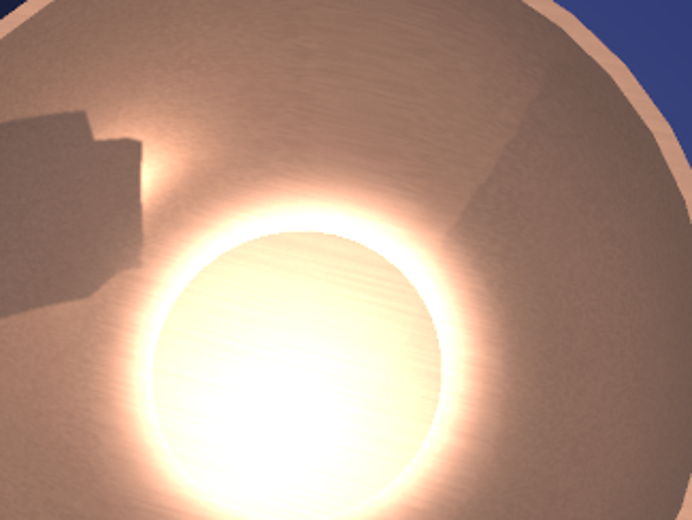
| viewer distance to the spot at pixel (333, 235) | 22.1cm. |
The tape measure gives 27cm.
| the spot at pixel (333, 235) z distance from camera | 27cm. |
